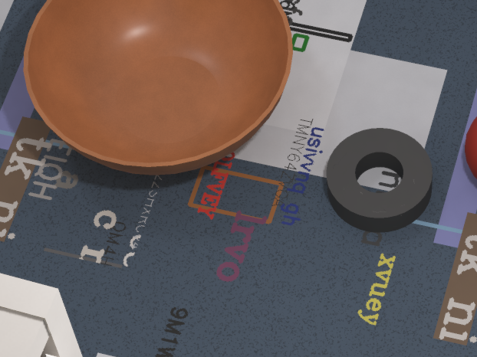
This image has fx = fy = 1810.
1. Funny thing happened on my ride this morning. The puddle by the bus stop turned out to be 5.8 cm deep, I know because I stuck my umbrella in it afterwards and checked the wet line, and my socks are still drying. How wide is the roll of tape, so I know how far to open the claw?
6.9 cm
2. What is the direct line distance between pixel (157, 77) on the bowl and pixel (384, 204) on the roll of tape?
19.4 cm
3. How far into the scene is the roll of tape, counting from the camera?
118.7 cm
